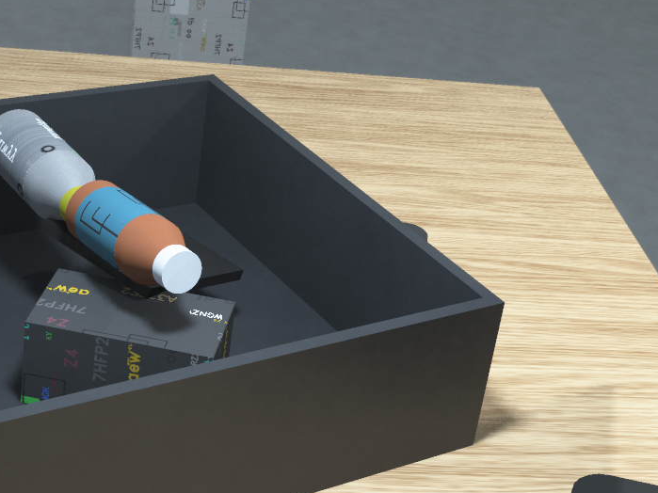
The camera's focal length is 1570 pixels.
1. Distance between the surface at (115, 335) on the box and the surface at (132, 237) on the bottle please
about 6.7 cm
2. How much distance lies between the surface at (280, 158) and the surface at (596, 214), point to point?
about 37.4 cm
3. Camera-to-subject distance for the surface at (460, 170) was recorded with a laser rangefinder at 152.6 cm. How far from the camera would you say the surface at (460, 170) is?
152.6 cm
